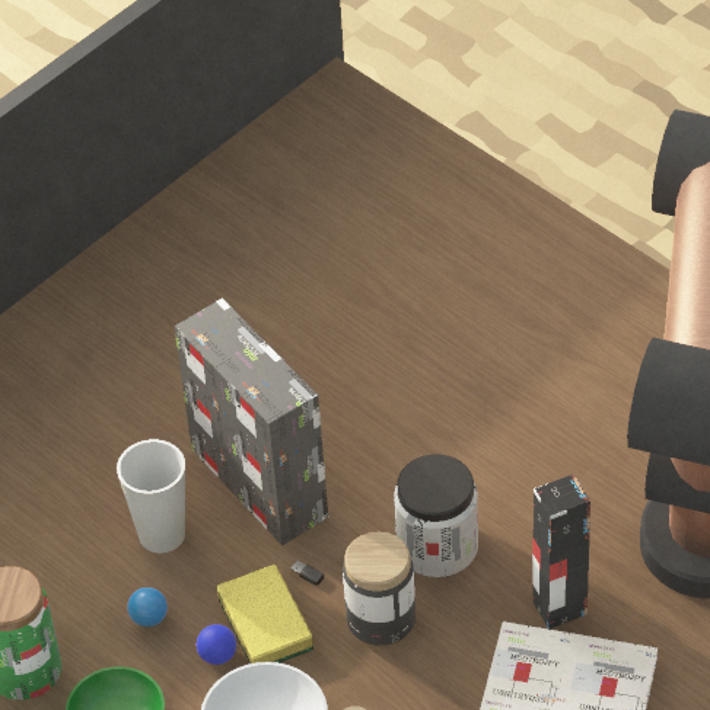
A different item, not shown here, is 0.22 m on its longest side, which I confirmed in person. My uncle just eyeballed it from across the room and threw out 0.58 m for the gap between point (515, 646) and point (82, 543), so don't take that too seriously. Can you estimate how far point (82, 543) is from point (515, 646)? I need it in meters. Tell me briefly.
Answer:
Roughly 0.47 m.
